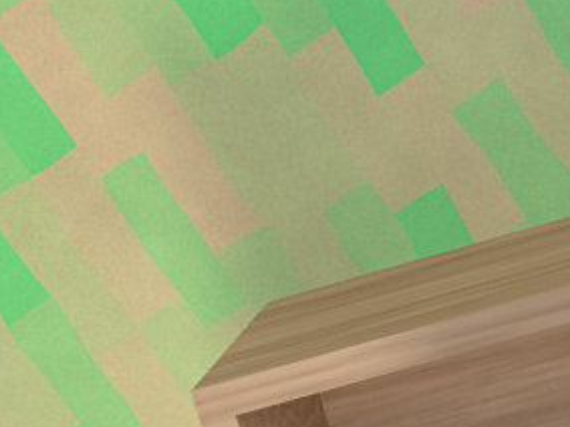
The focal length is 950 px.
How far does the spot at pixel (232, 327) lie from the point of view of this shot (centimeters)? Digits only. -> 20.1
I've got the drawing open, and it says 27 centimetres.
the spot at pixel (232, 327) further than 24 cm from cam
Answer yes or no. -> yes
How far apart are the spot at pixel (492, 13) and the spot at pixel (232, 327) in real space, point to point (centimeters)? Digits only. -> 11.2
